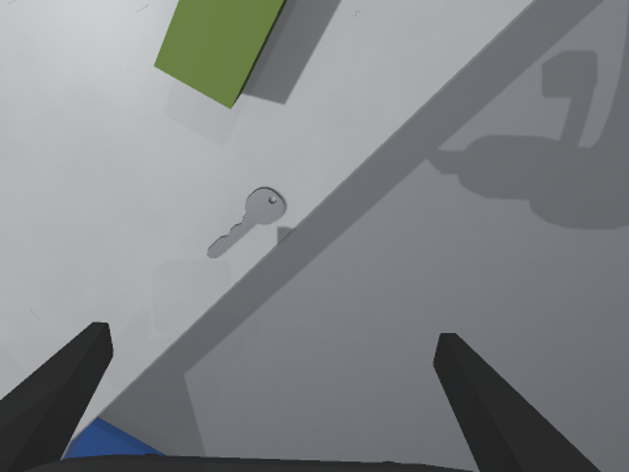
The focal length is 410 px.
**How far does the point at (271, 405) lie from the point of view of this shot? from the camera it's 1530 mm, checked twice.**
1530 mm

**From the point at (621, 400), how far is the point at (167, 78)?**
1957 mm

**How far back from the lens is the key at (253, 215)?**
261 mm

